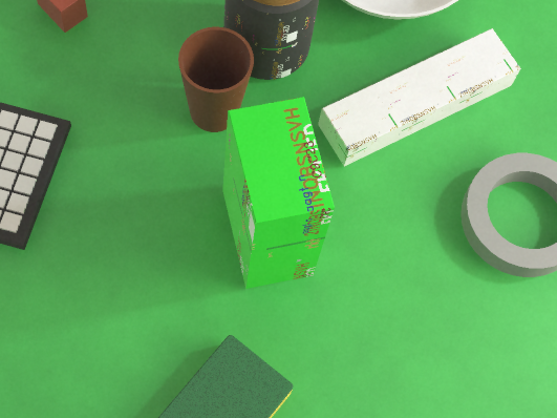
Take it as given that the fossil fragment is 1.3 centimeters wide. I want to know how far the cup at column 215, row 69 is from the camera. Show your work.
Physical size ≈ 6.3 cm
Edges: (179, 68), (246, 88)
Size in pixels = √((246 - 179)² + (88 - 68)²) = 70 px
Focal length ≈ 1090 px
Depth = focal length × physical size / size in pixels = 1090 × 6.3 / 70 = 98.1 cm
